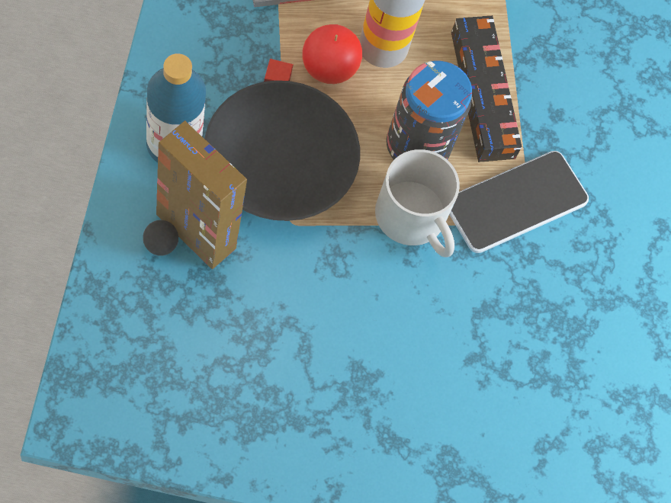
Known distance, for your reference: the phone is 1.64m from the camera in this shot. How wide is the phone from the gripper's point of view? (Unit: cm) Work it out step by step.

Distance from the camera = 164.0 cm, as given
Opposite edges: (504, 172), (530, 230)
Span in pixels = sqrt((530 - 504)**2 + (230 - 172)**2) = 64 px
Focal length ~ 1510 px
Physical span = distance from the camera * span in pixels / focal length = 164.0 * 64 / 1510 = 7.0 cm
